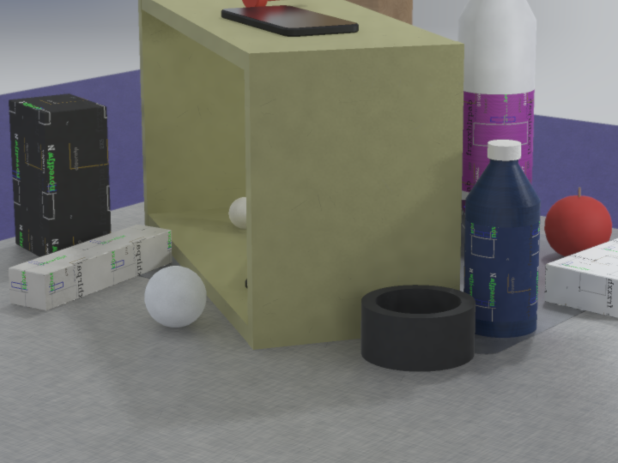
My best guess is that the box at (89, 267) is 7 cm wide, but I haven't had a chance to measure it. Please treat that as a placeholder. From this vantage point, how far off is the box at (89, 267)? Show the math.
Physical size ≈ 5.2 cm
Edge pixels: (82, 243), (99, 290)
Size in pixels = √((99 − 82)² + (290 − 243)²) = 50 px
Focal length ≈ 1690 px
Depth = focal length × physical size / size in pixels = 1690 × 5.2 / 50 = 175.8 cm
